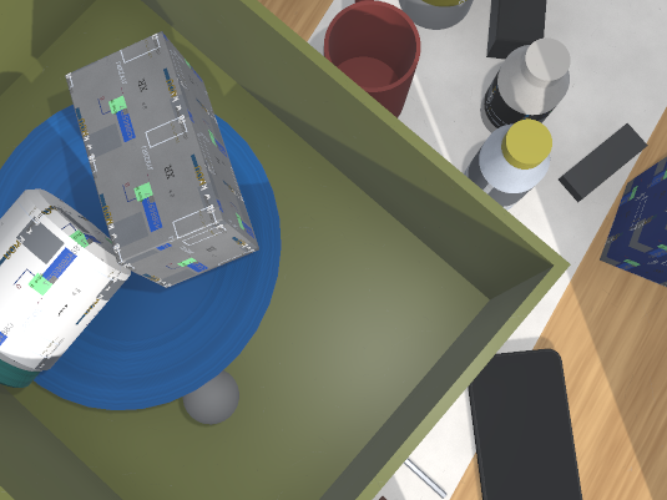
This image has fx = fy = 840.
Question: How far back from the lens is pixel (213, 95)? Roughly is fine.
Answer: 26 inches

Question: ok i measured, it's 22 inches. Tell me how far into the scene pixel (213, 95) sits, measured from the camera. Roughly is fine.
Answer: 22 inches

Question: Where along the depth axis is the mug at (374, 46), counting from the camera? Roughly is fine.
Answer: 22 inches

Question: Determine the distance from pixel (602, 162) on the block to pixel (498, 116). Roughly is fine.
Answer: 3 inches

